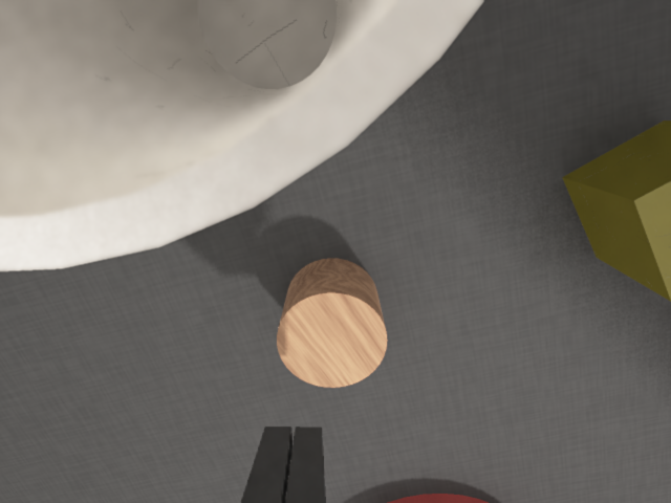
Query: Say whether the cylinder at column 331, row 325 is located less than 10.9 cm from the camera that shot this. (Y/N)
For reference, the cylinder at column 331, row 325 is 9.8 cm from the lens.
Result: Y.
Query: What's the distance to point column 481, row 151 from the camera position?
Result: Approximately 10.6 cm.
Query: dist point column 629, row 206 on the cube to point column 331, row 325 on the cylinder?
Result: Approximately 7.1 cm.
